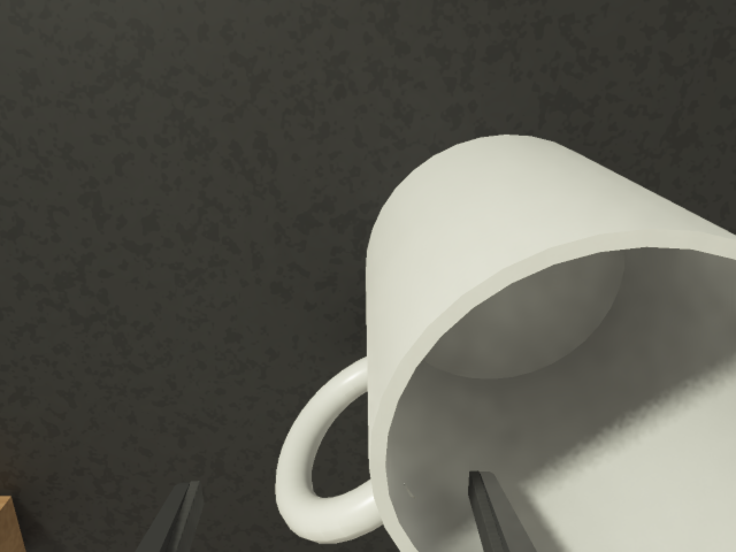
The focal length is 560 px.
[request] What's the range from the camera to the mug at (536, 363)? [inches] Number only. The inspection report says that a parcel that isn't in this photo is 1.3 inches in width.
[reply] 8
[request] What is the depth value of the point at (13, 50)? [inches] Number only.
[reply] 6.5
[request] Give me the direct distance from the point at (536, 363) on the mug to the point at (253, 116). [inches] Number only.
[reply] 5
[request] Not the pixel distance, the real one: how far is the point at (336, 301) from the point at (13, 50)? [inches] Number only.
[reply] 4.8
